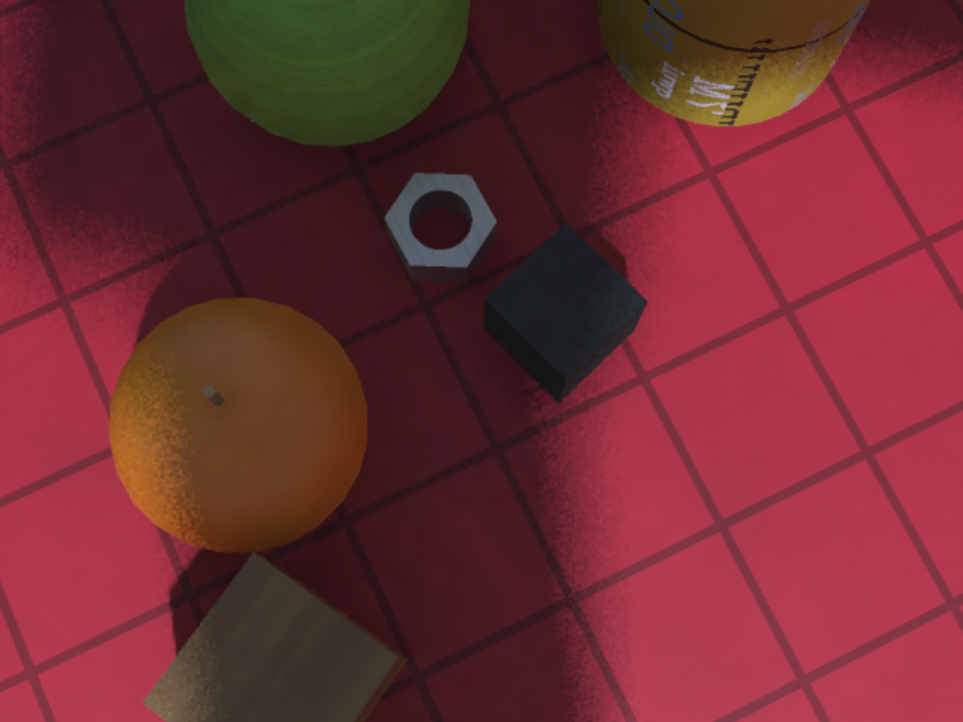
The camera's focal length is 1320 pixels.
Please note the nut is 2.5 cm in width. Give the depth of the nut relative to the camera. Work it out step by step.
Real span ≈ 2.5 cm (given)
Edges: (387, 225), (495, 229)
Apparent span = sqrt((495 - 387)^2 + (229 - 225)^2) = 108 px
Distance = focal length * real span / apparent span = 1320 * 2.5 / 108 = 30.6 cm
